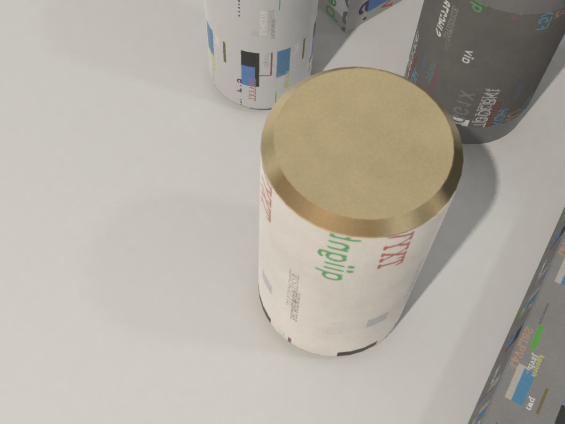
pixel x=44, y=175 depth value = 386 mm
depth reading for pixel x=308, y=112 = 260 mm
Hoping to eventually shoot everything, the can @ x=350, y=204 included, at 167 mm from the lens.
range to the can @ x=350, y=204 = 244 mm
